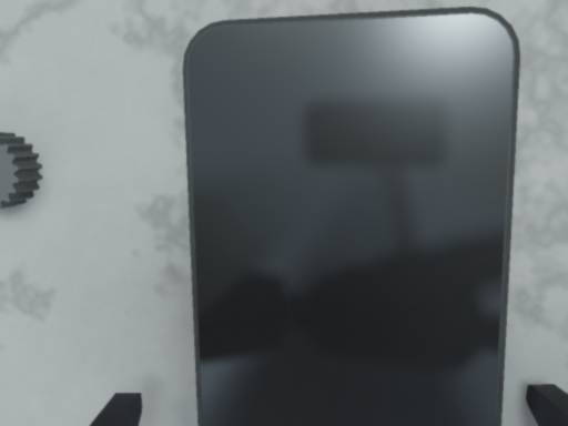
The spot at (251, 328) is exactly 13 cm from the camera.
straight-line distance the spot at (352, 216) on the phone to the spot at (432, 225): 1.9 cm
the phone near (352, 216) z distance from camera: 12.2 cm
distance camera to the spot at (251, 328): 13 cm
